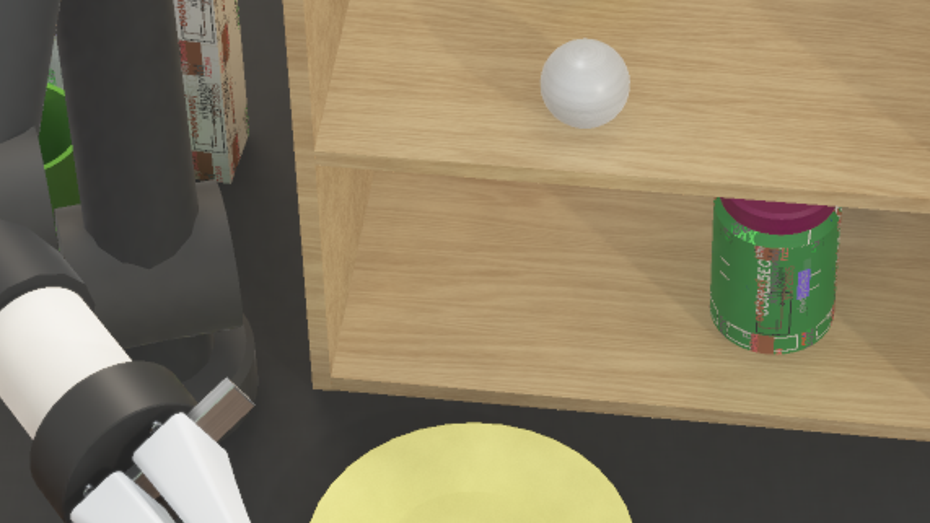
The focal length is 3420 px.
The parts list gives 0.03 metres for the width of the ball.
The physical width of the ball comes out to 0.03 metres.
